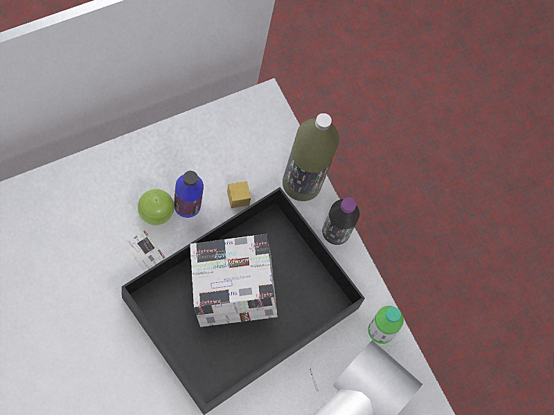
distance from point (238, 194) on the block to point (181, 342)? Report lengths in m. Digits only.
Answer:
0.34
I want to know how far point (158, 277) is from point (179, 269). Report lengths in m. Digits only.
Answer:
0.05
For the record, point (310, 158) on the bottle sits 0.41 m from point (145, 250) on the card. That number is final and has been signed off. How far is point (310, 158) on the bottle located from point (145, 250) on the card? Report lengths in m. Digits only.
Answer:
0.41
